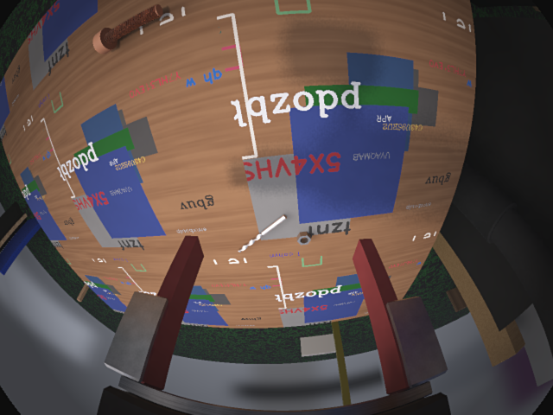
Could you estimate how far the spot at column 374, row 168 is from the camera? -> I'd say 170 mm.
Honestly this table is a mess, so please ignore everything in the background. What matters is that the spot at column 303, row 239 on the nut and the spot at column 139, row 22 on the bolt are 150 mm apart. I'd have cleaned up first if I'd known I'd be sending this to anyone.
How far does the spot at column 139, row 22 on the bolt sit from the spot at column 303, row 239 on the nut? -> I'll go with the given 150 mm.
